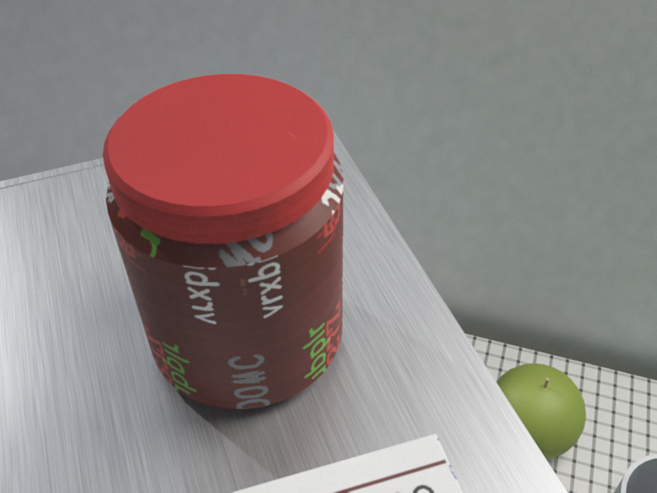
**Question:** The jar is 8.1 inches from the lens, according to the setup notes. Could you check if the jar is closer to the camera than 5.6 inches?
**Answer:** Nope.

